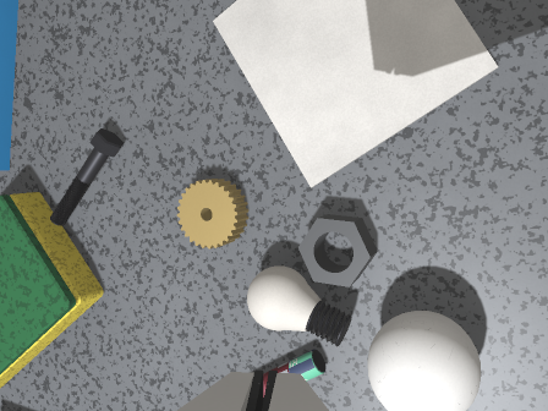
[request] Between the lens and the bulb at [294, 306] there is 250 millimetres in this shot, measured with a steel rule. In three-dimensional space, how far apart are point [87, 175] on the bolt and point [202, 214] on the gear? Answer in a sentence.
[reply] It comes to 81 millimetres.
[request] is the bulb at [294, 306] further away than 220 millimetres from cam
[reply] Yes
